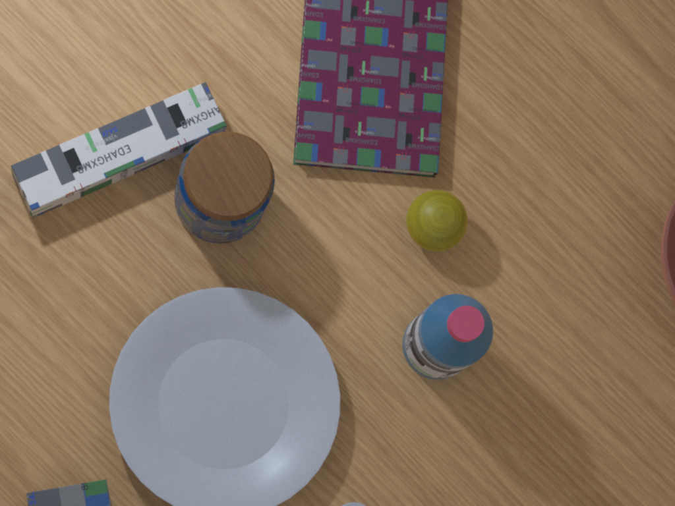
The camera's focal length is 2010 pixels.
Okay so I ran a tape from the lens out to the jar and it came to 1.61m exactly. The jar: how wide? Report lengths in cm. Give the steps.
Depth = 161.0 cm (as stated)
Endpoints: (180, 166), (265, 207)
Size in pixels = sqrt((265 - 180)**2 + (207 - 166)**2) = 94 px
Actual size = depth * size in pixels / focal length = 161.0 * 94 / 2010 = 7.5 cm
